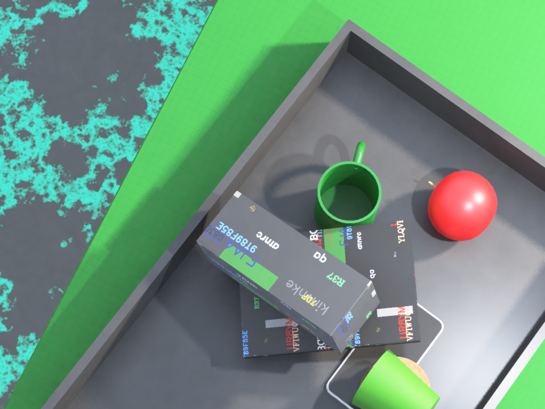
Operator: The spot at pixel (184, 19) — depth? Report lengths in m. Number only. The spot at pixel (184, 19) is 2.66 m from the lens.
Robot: 2.66
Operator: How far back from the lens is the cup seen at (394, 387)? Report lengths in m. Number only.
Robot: 1.55
